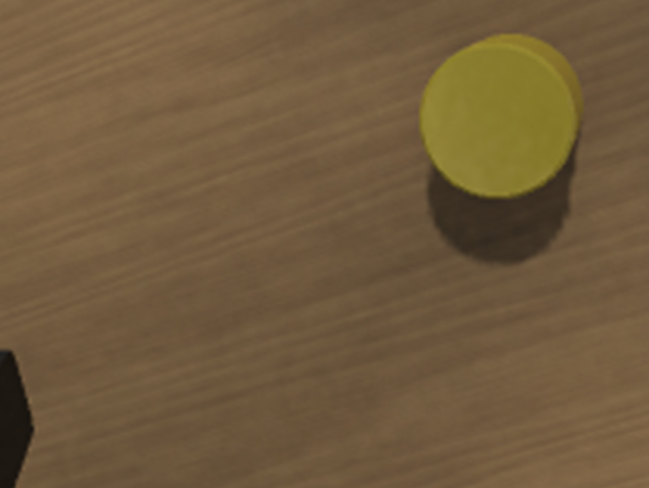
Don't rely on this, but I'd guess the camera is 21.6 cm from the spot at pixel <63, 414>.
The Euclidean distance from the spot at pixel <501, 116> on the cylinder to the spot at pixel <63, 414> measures 19.3 cm.
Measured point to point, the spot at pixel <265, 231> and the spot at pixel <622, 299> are 11.3 cm apart.
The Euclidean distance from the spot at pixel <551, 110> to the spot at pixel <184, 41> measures 12.2 cm.
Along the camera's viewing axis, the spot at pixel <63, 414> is 38.8 cm out.
